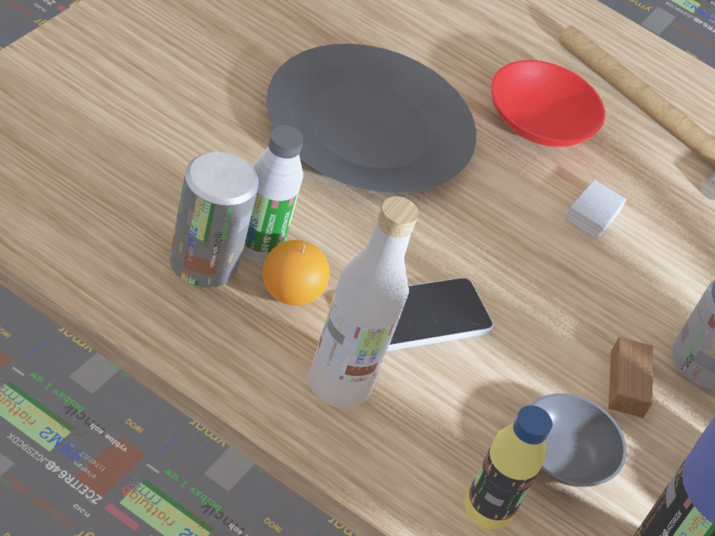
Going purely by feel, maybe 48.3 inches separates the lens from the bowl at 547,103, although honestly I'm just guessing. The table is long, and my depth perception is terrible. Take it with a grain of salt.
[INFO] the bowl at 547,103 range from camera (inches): 65.2
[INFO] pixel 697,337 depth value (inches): 54.6
